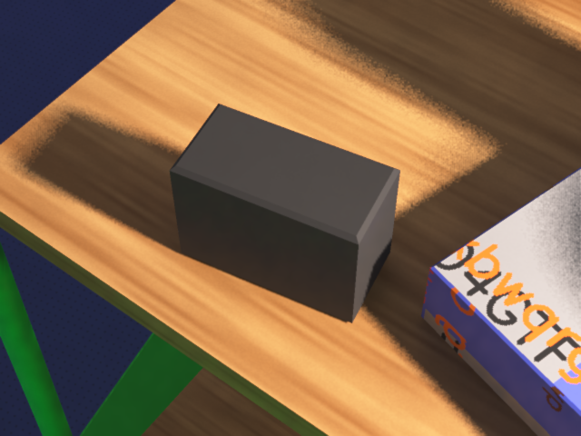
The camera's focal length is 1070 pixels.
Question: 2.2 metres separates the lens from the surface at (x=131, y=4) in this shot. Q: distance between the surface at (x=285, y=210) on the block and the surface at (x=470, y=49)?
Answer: ~0.142 metres

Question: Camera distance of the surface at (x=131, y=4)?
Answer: 2.2 metres

